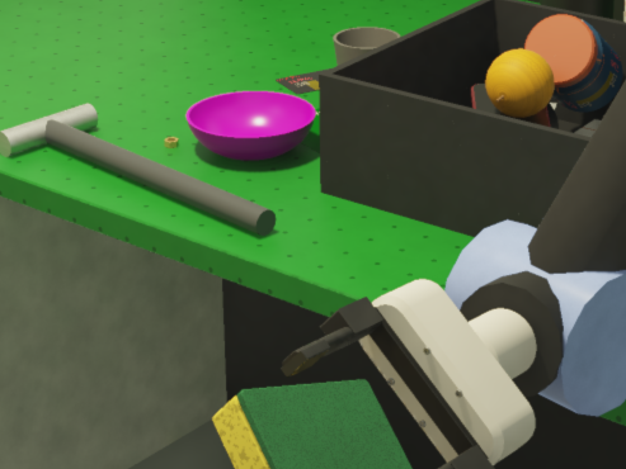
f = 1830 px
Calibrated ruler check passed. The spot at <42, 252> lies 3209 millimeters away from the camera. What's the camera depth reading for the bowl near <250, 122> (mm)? 2410 millimeters
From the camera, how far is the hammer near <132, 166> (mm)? 2253 millimeters
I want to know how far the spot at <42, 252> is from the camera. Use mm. 3209 millimeters
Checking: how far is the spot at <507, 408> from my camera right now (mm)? 1504 millimeters
